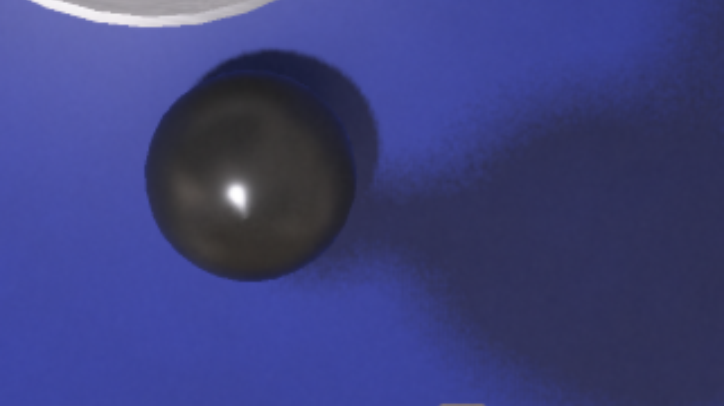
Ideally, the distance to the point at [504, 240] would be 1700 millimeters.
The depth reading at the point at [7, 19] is 300 millimeters.
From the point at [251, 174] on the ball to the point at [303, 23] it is 71 millimeters.
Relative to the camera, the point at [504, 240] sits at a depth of 351 millimeters.
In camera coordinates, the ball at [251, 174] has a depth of 262 millimeters.
